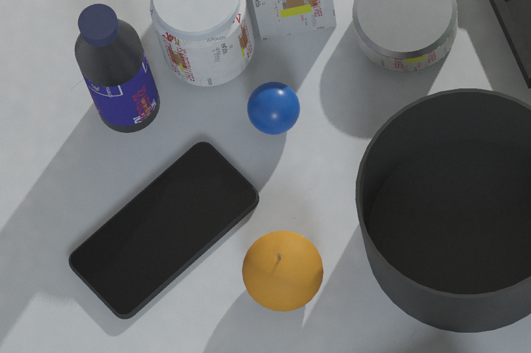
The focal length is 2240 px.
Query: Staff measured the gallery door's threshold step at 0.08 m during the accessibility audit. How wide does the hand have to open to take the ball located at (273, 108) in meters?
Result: Just about 0.04 m.
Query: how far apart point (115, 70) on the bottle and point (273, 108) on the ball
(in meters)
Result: ~0.14 m
